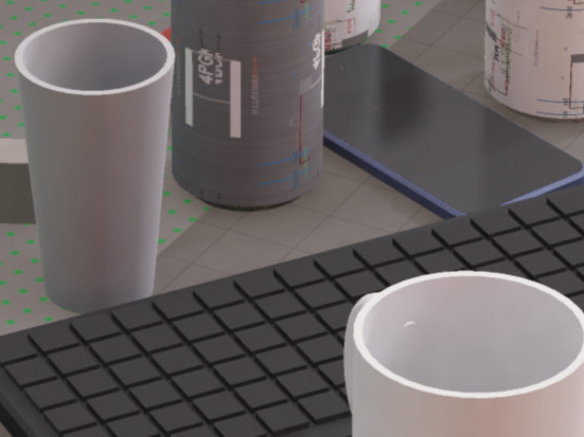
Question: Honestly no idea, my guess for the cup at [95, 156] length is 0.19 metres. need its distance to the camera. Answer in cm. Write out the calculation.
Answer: Real size: about 12.0 cm
Edges: (89, 19), (126, 301)
Apparent size = sqrt((126 - 89)^2 + (301 - 19)^2) = 284 px
Focal length: about 4350 px
Distance from the camera = focal length * real size / apparent size = 4350 * 12.0 / 284 = 183.8 cm
